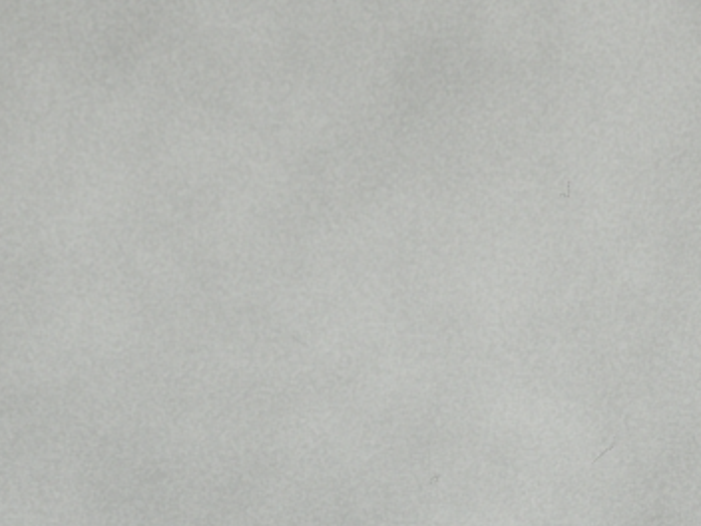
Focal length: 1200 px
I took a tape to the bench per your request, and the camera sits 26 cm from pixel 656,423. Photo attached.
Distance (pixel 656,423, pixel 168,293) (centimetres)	11
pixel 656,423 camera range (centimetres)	26
